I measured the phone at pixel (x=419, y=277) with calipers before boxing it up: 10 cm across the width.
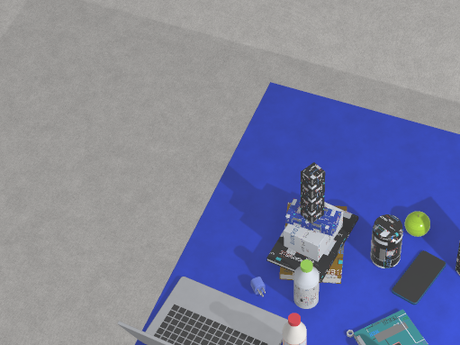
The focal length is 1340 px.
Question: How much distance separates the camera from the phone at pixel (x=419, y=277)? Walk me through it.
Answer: True size: about 10.0 cm, as given
Edge pixels: (407, 268), (430, 286)
Apparent size = sqrt((430 - 407)^2 + (286 - 268)^2) = 29 px
Depth = focal length * true size / apparent size = 1340 * 10.0 / 29 = 462.1 cm
